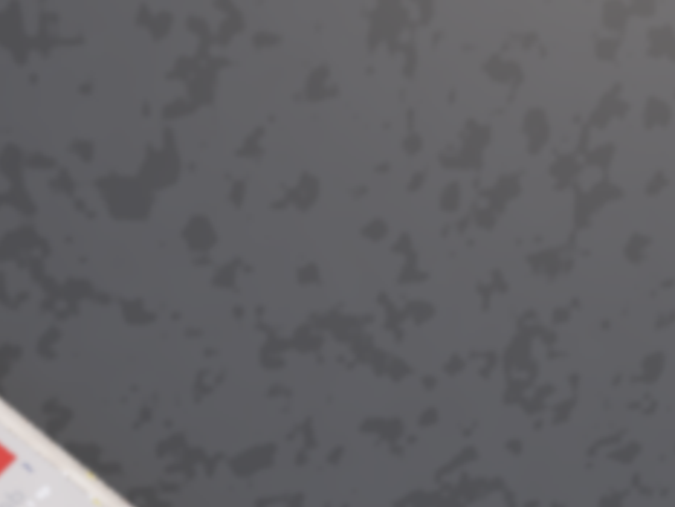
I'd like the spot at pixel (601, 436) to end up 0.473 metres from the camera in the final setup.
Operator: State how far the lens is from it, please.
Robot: 0.269 metres
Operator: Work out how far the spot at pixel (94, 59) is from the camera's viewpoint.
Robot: 0.203 metres
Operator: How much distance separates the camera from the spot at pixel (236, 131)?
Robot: 0.216 metres
